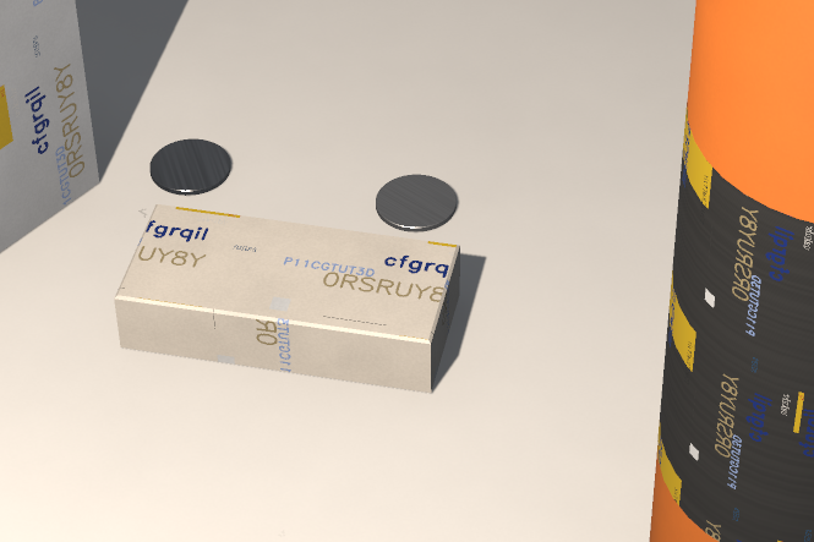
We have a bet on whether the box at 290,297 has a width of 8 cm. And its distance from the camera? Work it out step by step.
Physical span ≈ 4.5 cm
Edges: (276, 370), (297, 223)
Span in the image = √((297 - 276)² + (370 - 223)²) = 148 px
Focal length ≈ 2360 px
Depth = focal length × physical span / span in the image = 2360 × 4.5 / 148 = 71.8 cm
